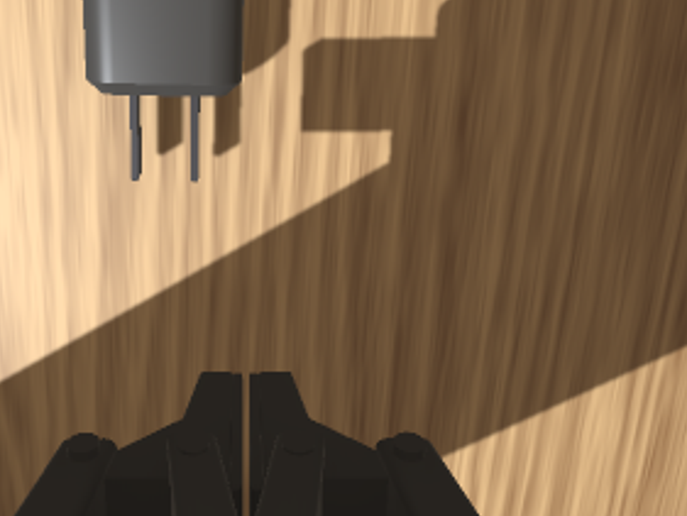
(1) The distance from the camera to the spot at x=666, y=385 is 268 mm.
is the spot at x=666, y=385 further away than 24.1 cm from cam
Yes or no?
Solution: Yes
